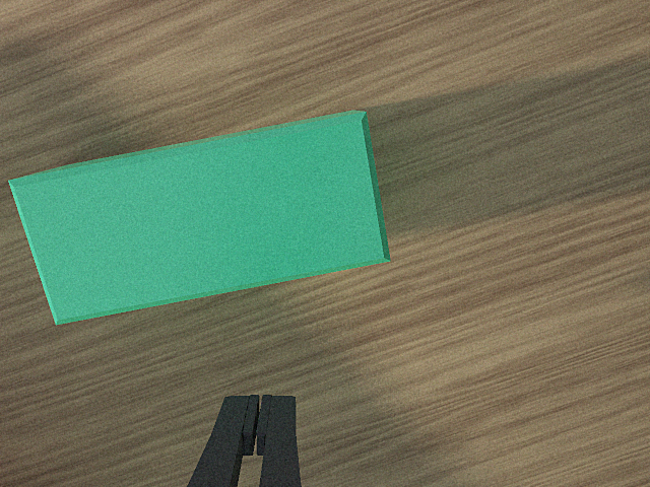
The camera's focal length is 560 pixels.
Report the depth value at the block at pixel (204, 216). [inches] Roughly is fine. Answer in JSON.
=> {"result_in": 5}
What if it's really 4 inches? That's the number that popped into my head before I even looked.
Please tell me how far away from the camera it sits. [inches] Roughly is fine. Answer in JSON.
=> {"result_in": 5}
